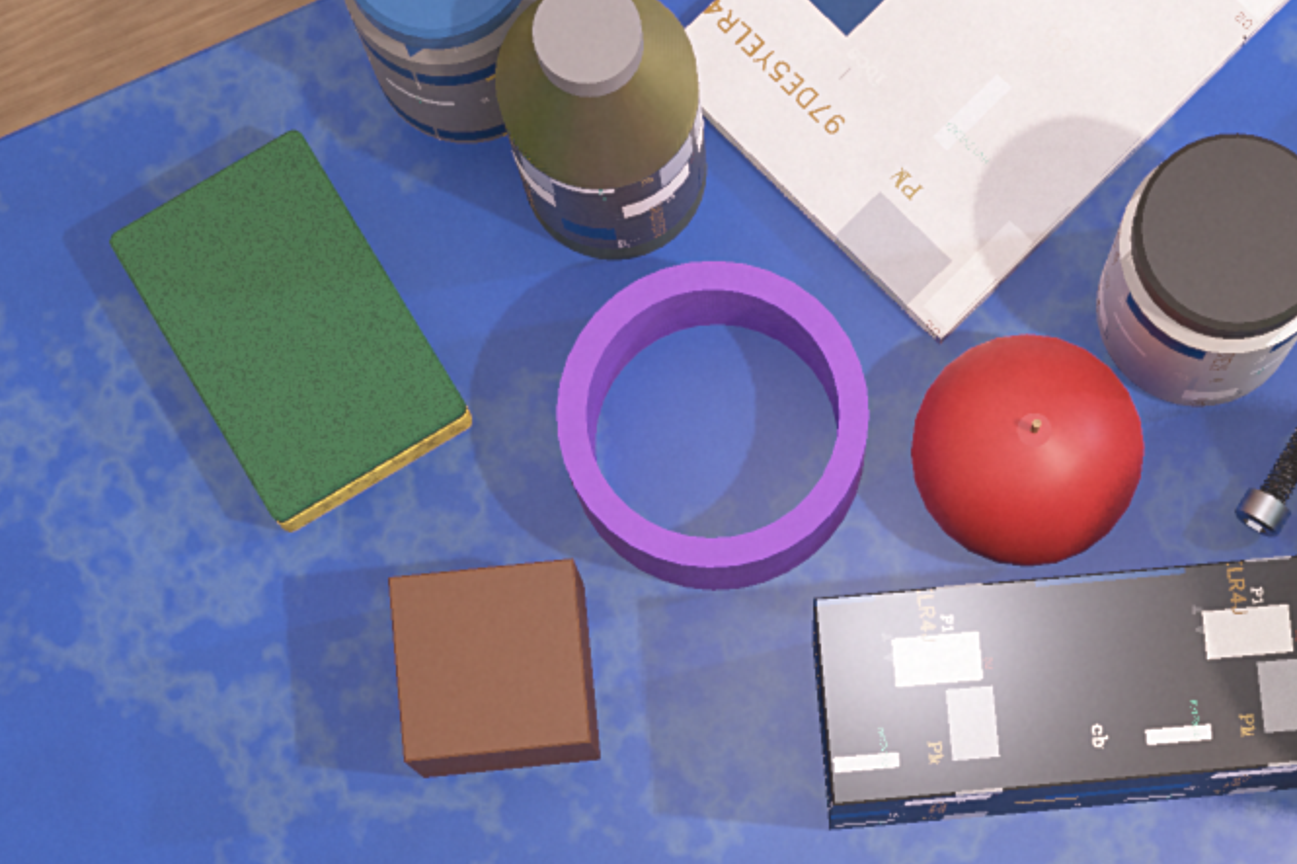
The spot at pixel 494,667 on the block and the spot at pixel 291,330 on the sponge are 130 mm apart.
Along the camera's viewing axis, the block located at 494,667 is 991 mm out.
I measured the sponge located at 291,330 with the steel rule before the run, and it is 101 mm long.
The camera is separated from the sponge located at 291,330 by 969 mm.
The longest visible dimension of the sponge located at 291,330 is 101 mm.
